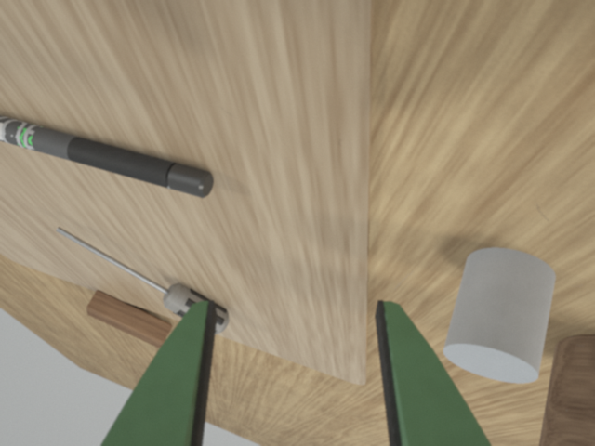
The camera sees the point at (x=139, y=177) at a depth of 7.7 inches.
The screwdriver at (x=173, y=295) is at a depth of 12.6 inches.
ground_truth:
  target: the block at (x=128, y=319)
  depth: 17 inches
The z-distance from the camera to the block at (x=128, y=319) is 17 inches.
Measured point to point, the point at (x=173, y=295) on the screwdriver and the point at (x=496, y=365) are 8 inches apart.
